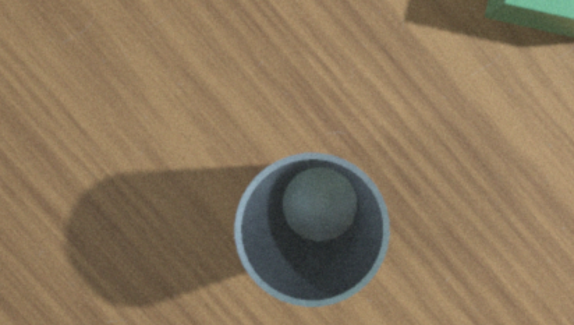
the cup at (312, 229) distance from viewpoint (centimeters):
48.9
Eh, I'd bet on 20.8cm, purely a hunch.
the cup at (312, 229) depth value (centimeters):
48.9
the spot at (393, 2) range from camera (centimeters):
48.1
